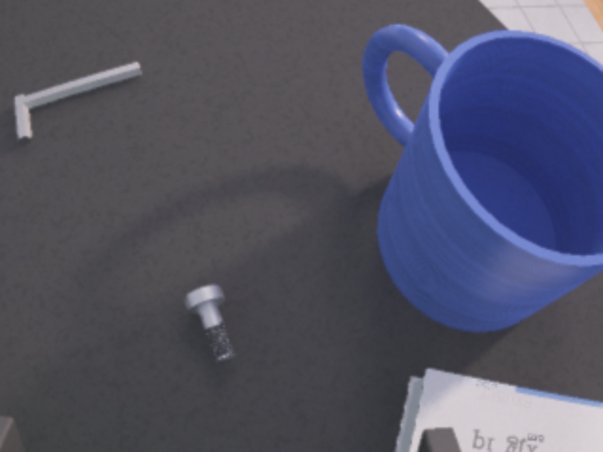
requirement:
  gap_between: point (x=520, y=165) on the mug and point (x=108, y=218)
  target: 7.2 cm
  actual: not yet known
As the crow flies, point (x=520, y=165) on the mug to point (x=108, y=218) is 18.8 cm.
